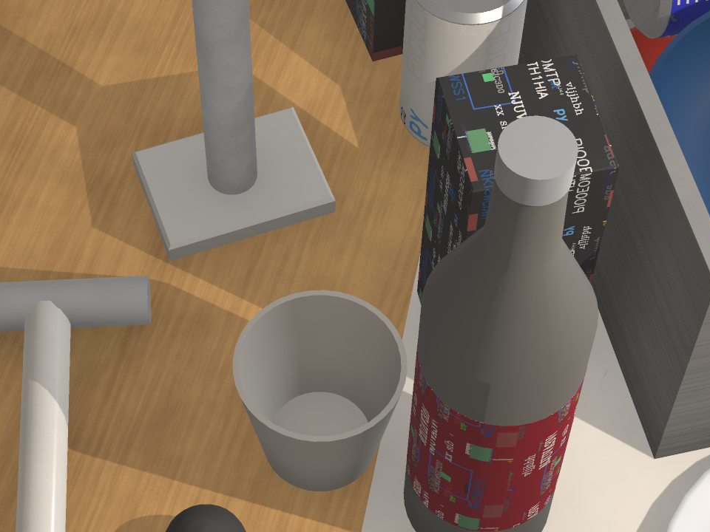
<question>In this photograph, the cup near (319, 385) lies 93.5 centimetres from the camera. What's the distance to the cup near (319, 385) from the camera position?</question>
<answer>93.5 centimetres.</answer>
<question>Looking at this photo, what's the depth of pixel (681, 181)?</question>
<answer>81.3 centimetres.</answer>
